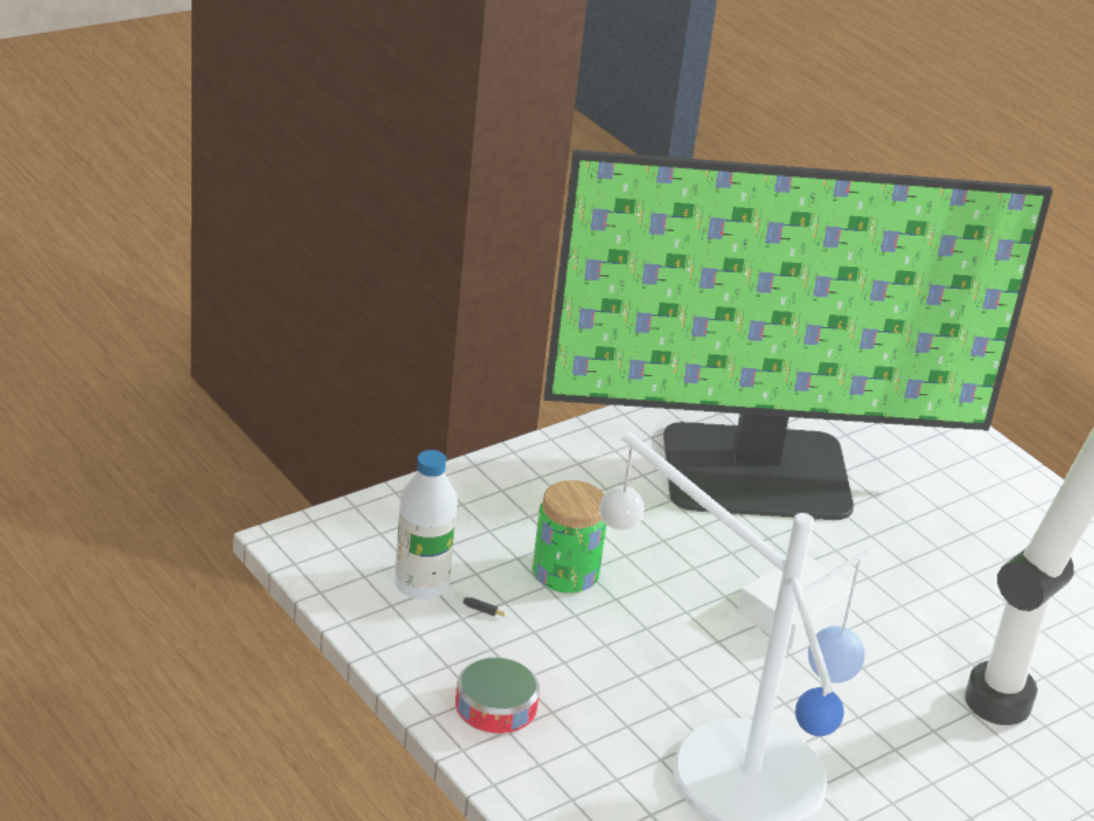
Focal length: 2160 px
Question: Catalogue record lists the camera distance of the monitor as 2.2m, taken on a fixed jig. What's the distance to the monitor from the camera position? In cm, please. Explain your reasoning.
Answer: Depth: about 220.0 cm (given)
No estimate is needed, so the answer is 220.0 cm.
